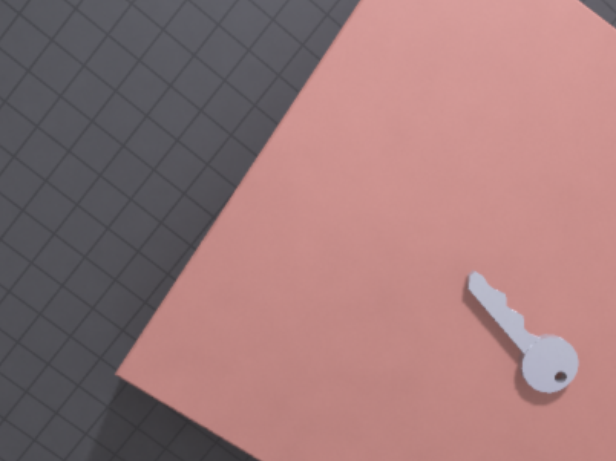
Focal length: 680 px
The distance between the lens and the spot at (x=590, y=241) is 219 mm.
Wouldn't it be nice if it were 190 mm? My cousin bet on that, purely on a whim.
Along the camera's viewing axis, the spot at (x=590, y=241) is 219 mm out.
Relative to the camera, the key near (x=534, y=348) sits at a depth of 219 mm.
